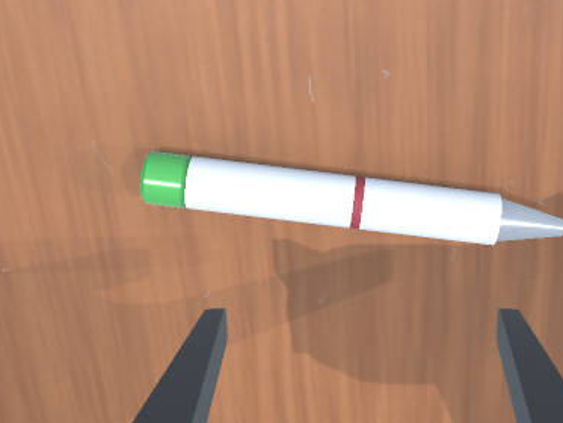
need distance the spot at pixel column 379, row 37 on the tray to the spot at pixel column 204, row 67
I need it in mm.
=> About 34 millimetres
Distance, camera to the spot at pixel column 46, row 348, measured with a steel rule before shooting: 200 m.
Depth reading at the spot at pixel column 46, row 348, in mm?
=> I think there's been a mix-up: it looks like 200 millimetres, not 200 m.
